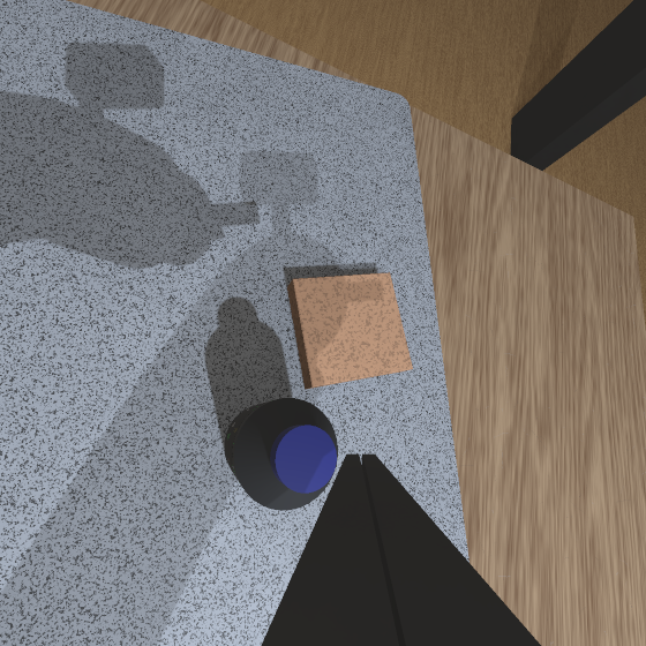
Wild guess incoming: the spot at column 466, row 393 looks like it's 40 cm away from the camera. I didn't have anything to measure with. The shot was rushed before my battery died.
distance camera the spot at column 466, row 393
Looks like 35.2 cm.
